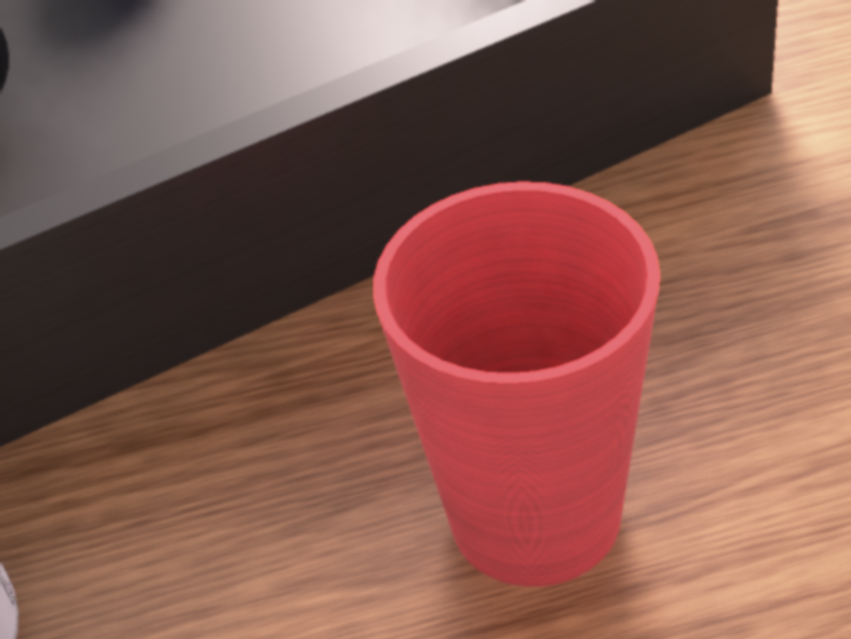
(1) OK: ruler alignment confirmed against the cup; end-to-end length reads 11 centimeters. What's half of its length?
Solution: 5.5 centimeters
